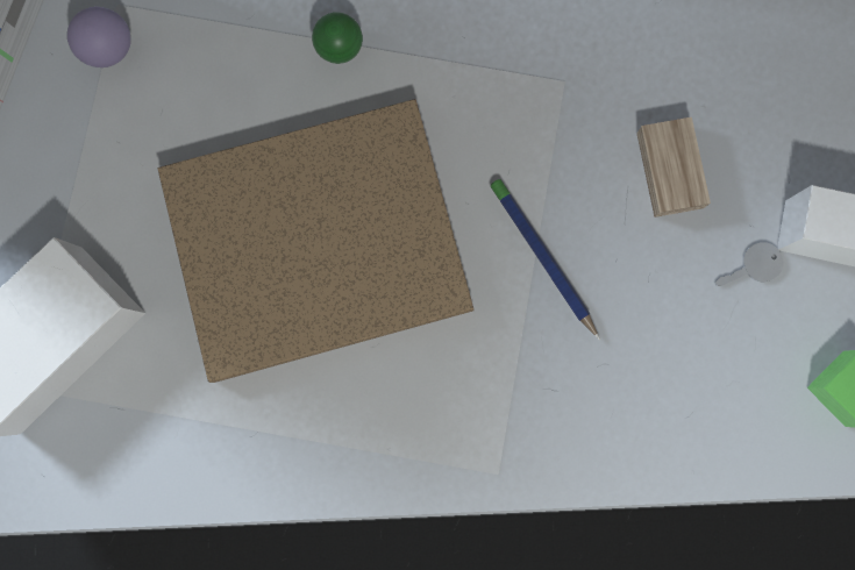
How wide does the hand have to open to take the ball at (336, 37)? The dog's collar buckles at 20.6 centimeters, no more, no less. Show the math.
Distance from the camera ≈ 71.4 cm
Opposite edges: (314, 26), (360, 49)
Size in pixels = sqrt((360 - 314)^2 + (49 - 26)^2) = 51 px
Focal length ≈ 1010 px
Actual size = distance from the camera * size in pixels / focal length = 71.4 * 51 / 1010 = 3.6 cm
